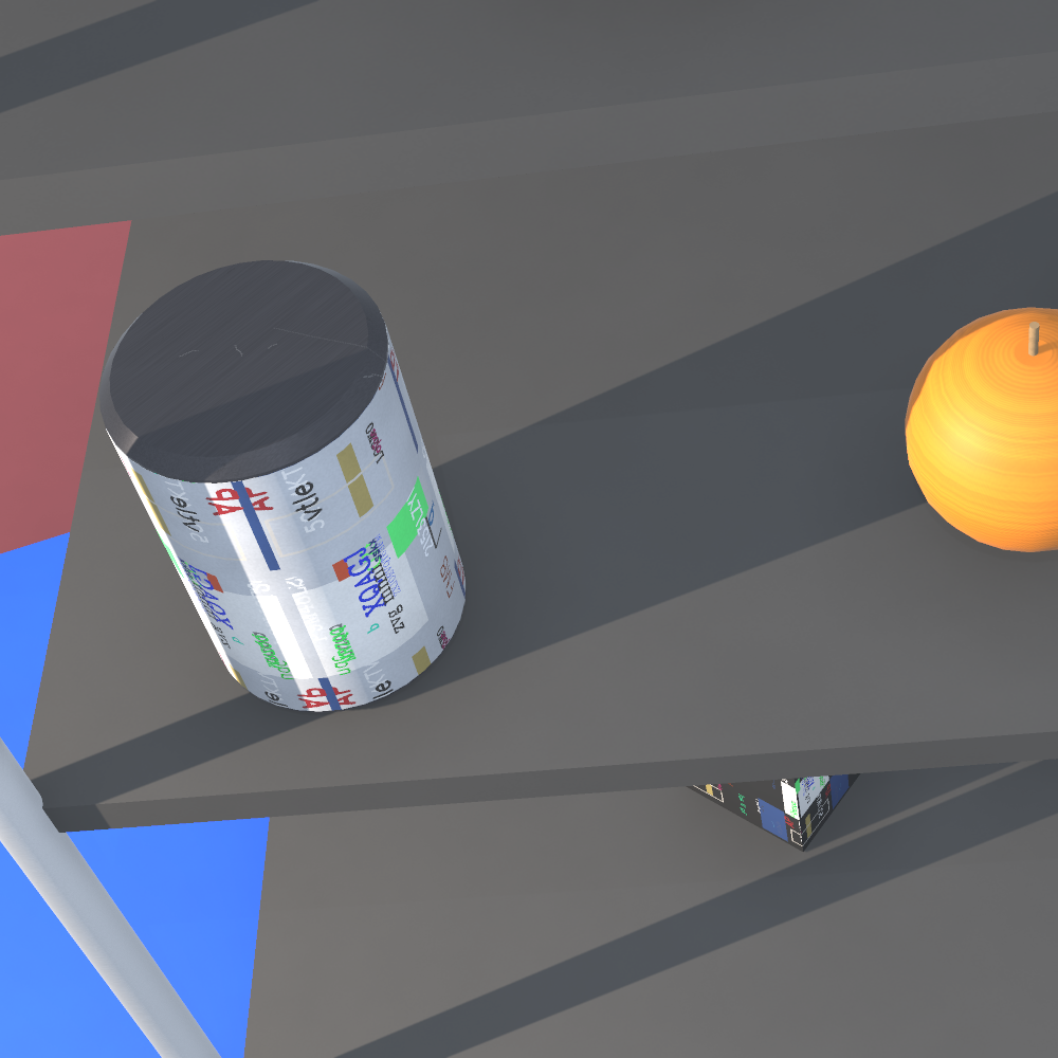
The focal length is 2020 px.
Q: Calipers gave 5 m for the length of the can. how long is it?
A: Roughly 5 in. The 5 m figure must have the wrong number or unit.
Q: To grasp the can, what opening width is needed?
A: 2.8 in
